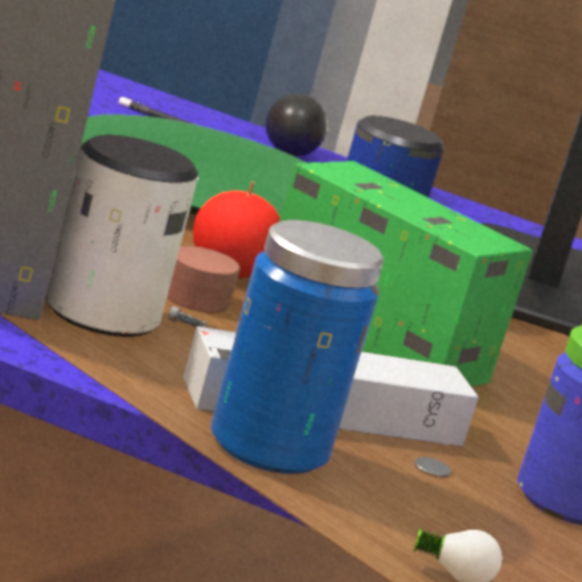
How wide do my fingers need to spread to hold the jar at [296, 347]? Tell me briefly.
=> Approximately 6.8cm.
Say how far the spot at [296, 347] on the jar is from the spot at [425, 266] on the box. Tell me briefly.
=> Just about 22.5cm.
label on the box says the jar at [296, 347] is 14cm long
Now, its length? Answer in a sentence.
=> You said it's 14cm.
